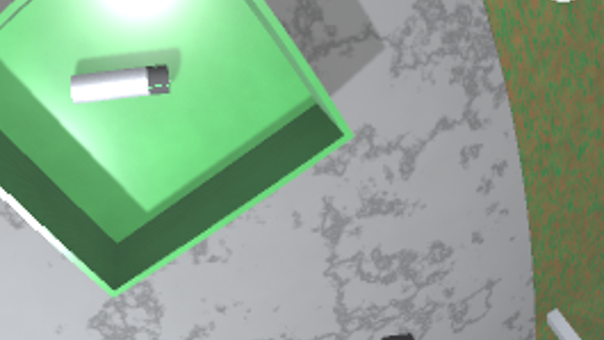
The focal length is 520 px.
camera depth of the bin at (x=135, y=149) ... 384 millimetres
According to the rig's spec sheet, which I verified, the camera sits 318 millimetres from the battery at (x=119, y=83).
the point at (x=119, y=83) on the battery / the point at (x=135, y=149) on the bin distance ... 61 millimetres
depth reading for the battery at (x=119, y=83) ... 318 millimetres
